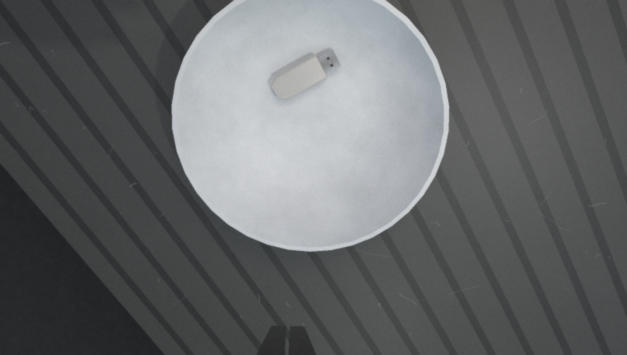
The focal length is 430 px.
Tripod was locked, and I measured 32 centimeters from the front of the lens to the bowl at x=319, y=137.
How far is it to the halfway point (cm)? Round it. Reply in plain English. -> Going by the figure you gave, it's 16 centimeters.
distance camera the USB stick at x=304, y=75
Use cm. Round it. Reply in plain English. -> The distance from the camera to the USB stick at x=304, y=75 is 30 centimeters.
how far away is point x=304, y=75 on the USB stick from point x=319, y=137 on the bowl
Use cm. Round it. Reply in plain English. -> A string stretched from point x=319, y=137 on the bowl to point x=304, y=75 on the USB stick would measure 5 centimeters.
